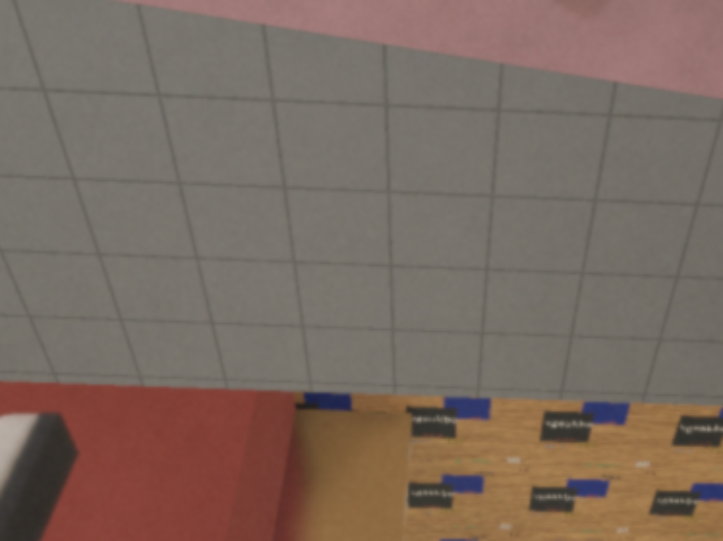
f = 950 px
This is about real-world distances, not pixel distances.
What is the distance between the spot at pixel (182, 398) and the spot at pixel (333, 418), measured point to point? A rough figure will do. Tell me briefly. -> They're about 46 cm apart.
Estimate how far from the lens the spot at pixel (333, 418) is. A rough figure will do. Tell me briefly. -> Roughly 199 cm from the viewpoint.
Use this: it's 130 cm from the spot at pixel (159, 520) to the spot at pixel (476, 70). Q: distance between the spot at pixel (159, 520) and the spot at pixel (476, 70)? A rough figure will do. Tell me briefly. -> Using the given value, 130 cm.
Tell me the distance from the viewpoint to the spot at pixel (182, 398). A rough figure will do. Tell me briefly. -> That's 166 cm.
